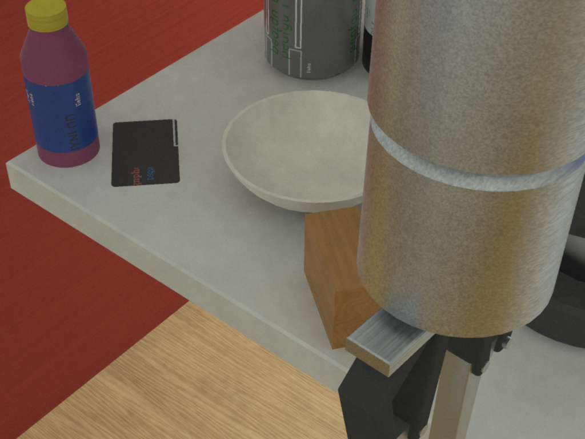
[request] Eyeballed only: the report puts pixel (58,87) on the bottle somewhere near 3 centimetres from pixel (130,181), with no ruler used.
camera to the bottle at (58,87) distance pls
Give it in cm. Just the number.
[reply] 78.4
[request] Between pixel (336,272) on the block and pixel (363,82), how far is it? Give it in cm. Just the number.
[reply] 30.8
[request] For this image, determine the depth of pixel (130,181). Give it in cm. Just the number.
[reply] 82.1
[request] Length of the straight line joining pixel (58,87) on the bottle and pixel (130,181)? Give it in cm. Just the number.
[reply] 9.3
